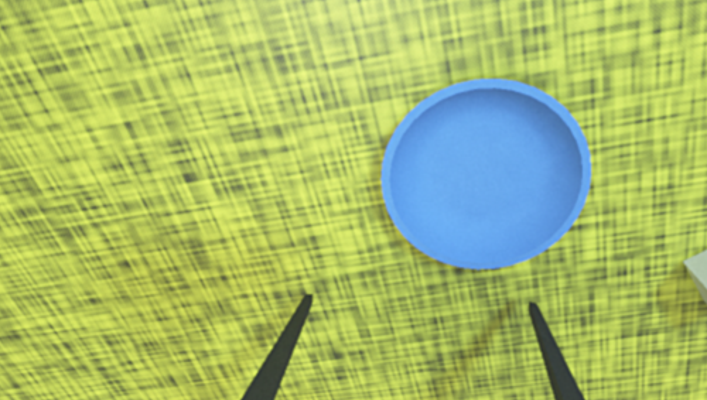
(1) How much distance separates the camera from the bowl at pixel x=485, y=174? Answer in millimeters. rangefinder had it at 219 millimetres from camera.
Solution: It's 219 millimetres.
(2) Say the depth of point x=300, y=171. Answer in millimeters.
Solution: That's 246 millimetres.
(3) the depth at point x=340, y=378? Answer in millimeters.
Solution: That's 318 millimetres.
